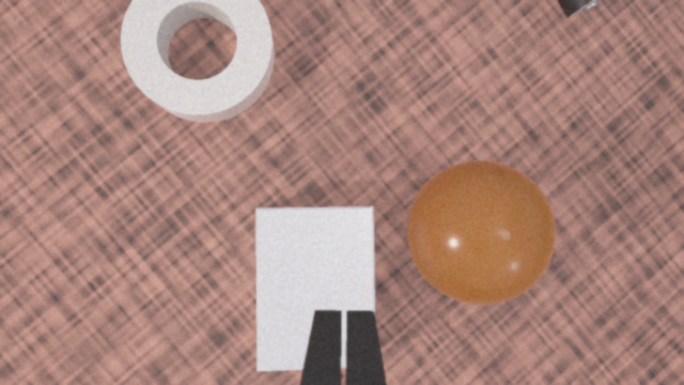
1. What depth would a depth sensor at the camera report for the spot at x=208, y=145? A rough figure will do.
9 in.
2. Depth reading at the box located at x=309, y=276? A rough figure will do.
8 in.
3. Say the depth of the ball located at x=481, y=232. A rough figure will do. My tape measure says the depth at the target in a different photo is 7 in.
7 in.
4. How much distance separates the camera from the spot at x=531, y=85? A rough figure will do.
10 in.
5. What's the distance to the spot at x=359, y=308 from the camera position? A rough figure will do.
8 in.
